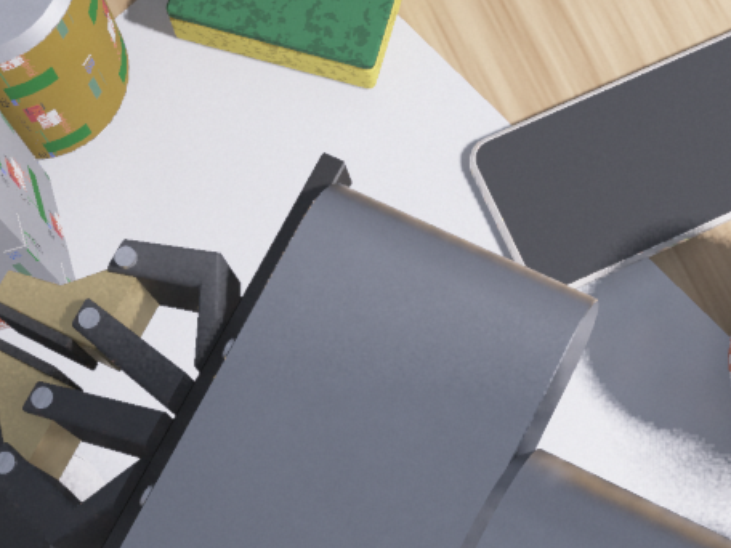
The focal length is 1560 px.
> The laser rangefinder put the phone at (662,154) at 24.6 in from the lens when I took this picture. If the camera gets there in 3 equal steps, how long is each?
8.2 in
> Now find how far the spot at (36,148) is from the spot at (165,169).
2.1 in
